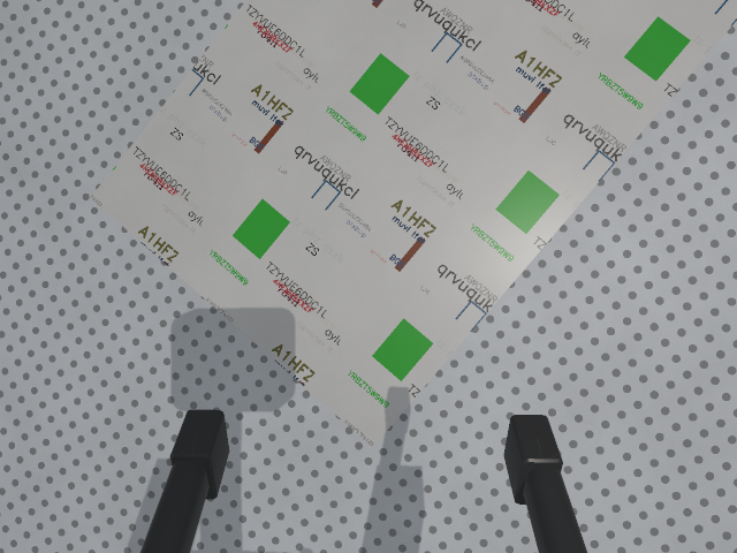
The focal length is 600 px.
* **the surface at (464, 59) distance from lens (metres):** 0.316
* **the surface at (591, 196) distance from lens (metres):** 0.307
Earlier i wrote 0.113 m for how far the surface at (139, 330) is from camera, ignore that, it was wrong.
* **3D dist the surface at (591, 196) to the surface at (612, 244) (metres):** 0.027
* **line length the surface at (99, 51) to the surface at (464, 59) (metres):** 0.205
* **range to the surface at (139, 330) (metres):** 0.334
